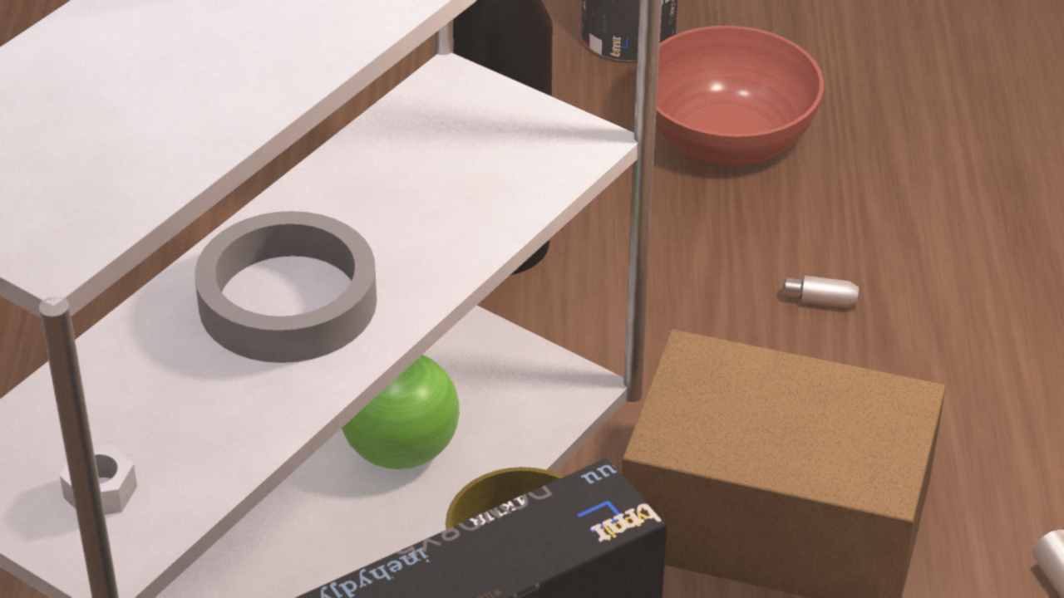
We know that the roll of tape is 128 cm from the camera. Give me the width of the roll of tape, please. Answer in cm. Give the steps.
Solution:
Depth ≈ 128.0 cm (as stated)
Opposite edges: (197, 294), (375, 279)
Apparent size = √((375 − 197)² + (294 − 279)²) = 179 px
Focal length ≈ 2370 px
True size = depth × apparent size ÷ focal length = 128.0 × 179 ÷ 2370 = 9.7 cm
